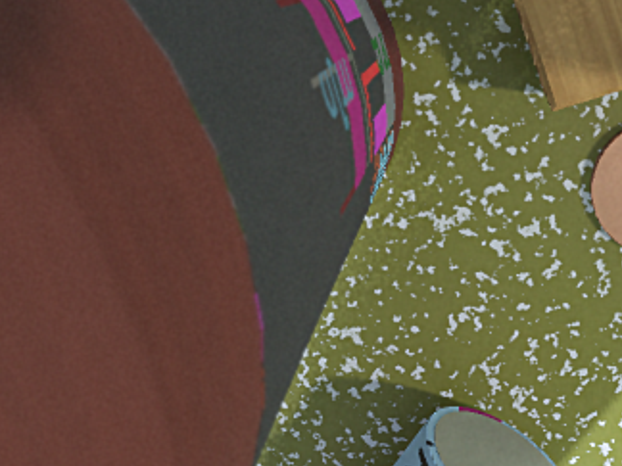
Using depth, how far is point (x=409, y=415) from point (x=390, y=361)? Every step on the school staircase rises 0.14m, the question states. 0.013m.
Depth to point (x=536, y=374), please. 0.144m.
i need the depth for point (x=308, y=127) 0.065m.
